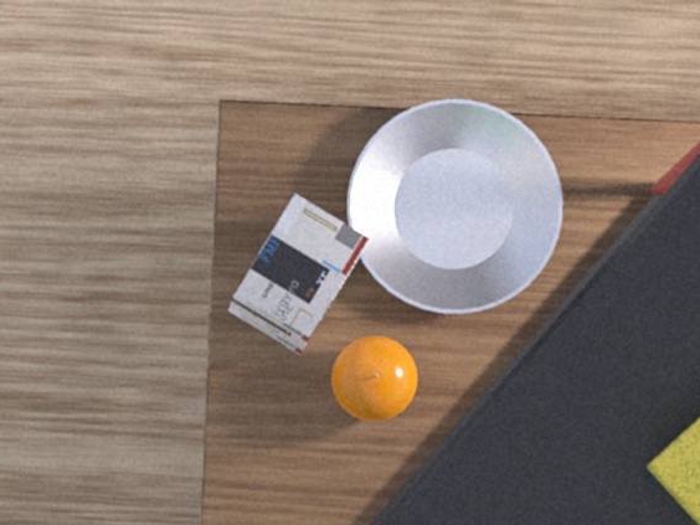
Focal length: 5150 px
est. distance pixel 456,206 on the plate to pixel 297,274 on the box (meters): 0.22
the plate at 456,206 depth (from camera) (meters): 3.9
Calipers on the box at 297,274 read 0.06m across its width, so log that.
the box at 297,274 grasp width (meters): 0.06
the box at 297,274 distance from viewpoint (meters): 3.56
